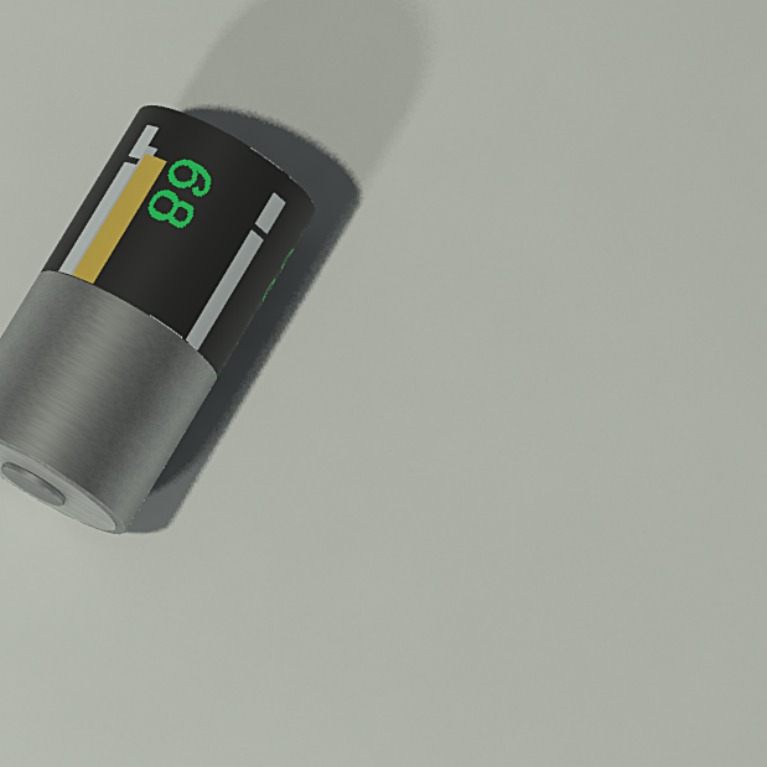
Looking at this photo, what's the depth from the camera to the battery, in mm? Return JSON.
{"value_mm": 785}
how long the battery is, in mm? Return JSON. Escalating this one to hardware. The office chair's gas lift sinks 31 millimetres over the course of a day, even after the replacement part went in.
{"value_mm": 65}
